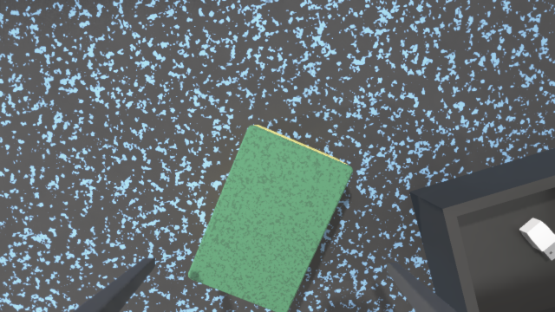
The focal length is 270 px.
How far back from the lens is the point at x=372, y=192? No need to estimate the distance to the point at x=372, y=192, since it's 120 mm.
120 mm.
